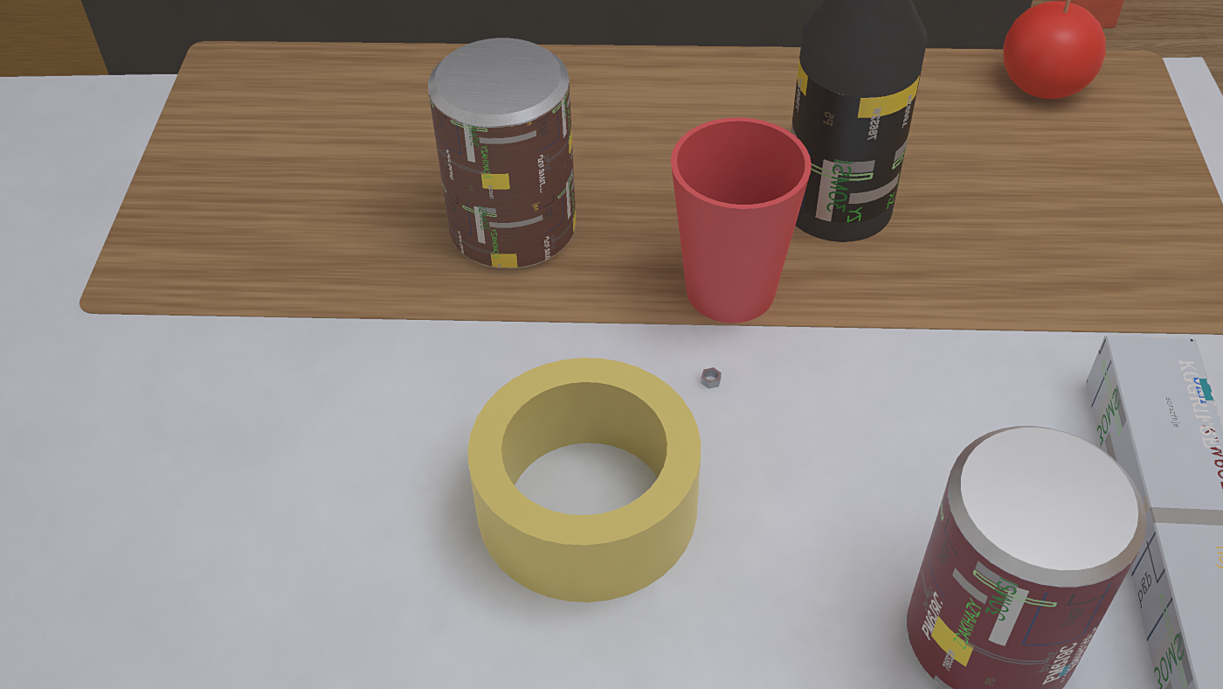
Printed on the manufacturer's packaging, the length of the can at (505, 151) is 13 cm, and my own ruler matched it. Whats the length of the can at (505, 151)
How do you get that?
Actual size = 13.0 cm (your figure)
Answer: 13.0 cm
